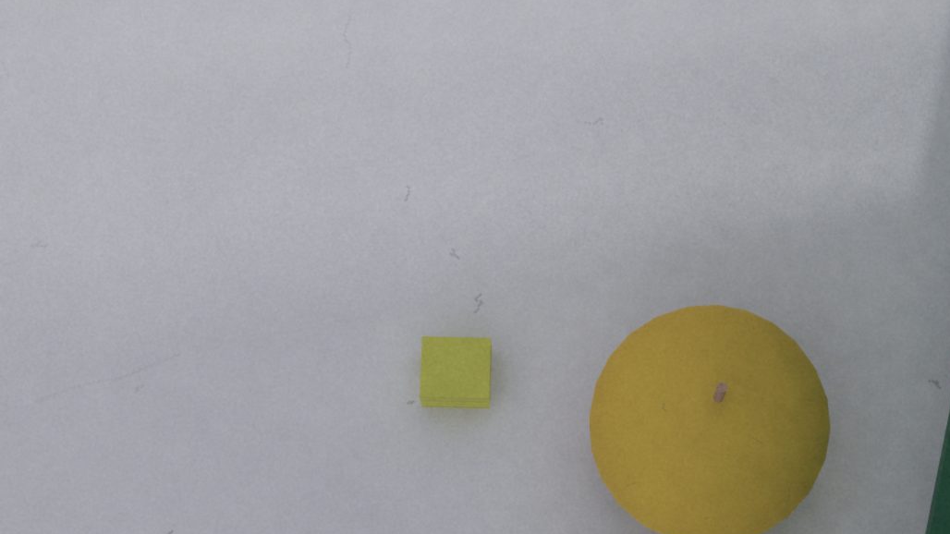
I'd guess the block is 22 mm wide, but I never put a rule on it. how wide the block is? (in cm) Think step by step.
Distance: about 56.0 cm
Opposite edges: (421, 371), (490, 373)
Size in pixels = sqrt((490 - 421)^2 + (373 - 371)^2) = 69 px
Focal length: about 2100 px
True size = distance * size in pixels / focal length = 56.0 * 69 / 2100 = 1.8 cm
